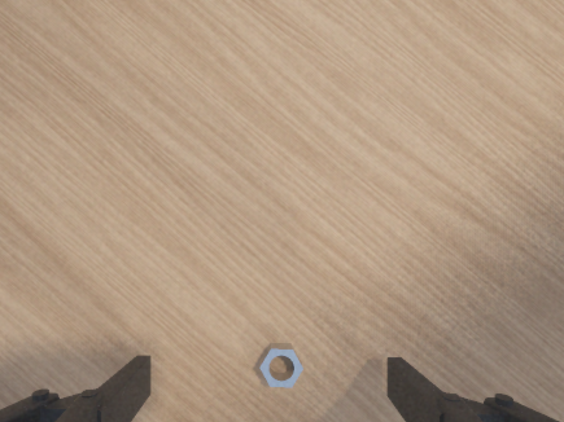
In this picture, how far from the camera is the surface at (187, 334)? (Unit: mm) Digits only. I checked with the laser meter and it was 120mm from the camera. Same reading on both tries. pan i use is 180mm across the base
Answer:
120
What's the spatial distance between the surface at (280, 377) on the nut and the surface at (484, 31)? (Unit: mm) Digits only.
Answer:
138
